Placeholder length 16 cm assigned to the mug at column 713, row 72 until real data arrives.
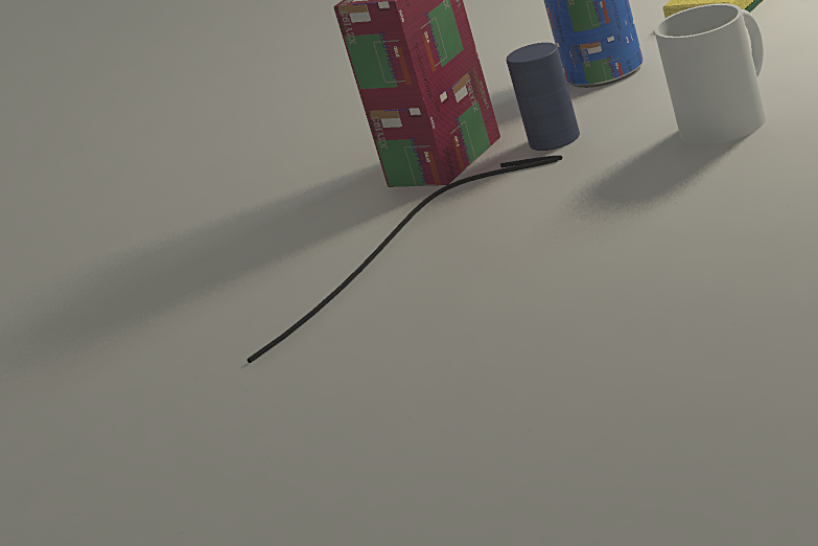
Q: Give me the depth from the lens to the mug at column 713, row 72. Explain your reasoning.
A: True size ≈ 11.8 cm
Edges: (701, 5), (734, 139)
Size in the image = √((734 − 701)² + (139 − 5)²) = 138 px
Focal length ≈ 2130 px
Depth = focal length × true size ÷ size in the image = 2130 × 11.8 ÷ 138 = 182.1 cm
